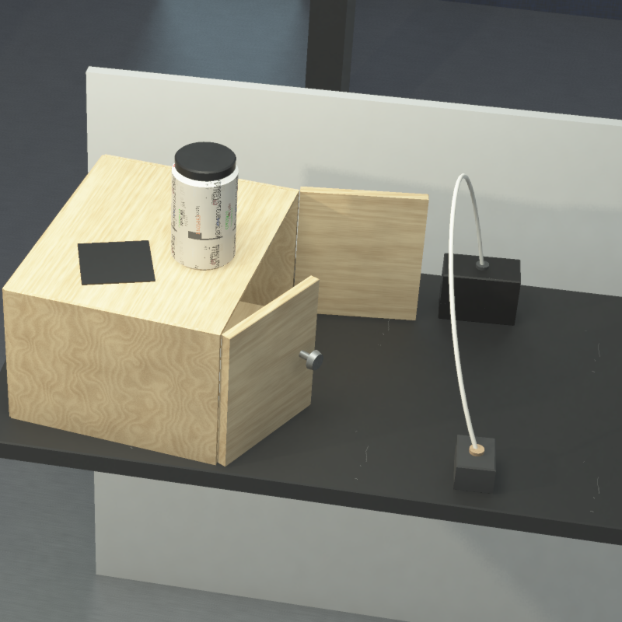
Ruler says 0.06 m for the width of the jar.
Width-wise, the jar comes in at 0.06 m.
